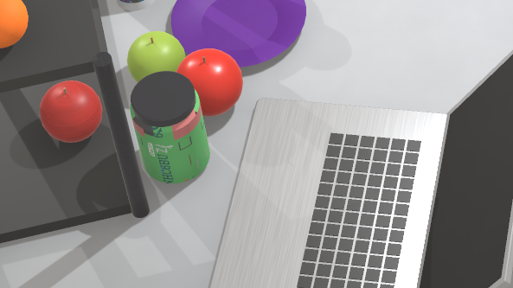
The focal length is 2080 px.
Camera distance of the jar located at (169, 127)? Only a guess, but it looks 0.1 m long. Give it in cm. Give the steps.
Actual size ~ 13.9 cm
Edges: (157, 71), (180, 181)
Size in pixels = sqrt((180 - 157)**2 + (181 - 71)**2) = 112 px
Depth = focal length * actual size / size in pixels = 2080 * 13.9 / 112 = 258.1 cm
